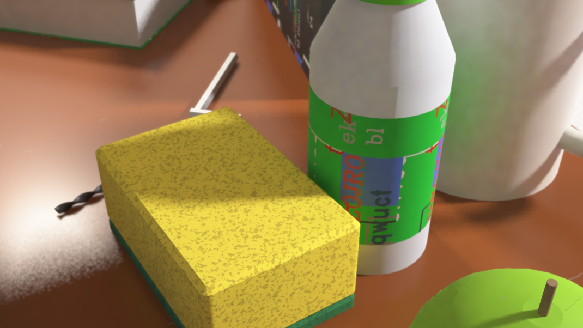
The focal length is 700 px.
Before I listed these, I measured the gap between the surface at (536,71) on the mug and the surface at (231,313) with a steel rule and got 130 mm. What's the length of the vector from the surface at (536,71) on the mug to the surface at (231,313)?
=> 130 mm
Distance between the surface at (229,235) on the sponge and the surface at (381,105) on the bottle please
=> approximately 56 mm
